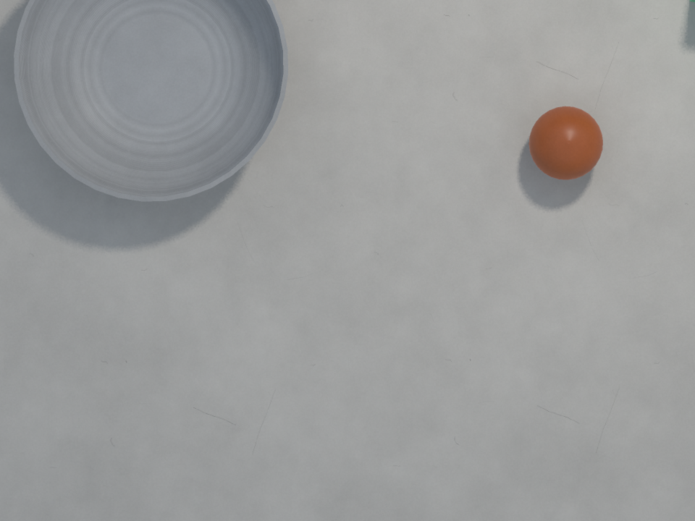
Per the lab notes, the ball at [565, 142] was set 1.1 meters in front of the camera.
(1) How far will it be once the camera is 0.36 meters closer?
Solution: 0.74 meters.
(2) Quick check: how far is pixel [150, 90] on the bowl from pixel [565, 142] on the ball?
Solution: Roughly 0.2 meters.
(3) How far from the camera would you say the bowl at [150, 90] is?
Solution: Roughly 1.13 meters.
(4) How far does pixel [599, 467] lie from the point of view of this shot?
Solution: Roughly 1.14 meters.
